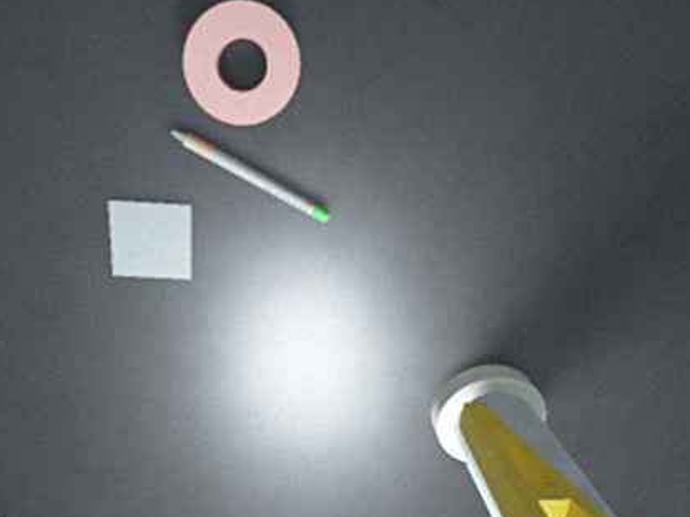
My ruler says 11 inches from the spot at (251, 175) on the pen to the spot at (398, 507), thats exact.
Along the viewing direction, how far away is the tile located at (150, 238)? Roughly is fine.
11 inches
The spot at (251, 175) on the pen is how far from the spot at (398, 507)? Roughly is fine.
11 inches
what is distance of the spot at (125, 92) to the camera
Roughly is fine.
9 inches
